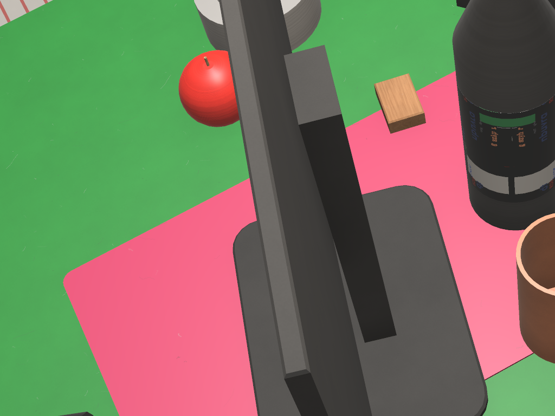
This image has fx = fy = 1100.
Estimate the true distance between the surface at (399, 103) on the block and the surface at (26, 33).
41.5 cm

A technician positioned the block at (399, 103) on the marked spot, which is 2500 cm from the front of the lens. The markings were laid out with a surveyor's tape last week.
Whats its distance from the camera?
That 2500 cm doesn't fit this picture. I'd estimate 95.2 cm.

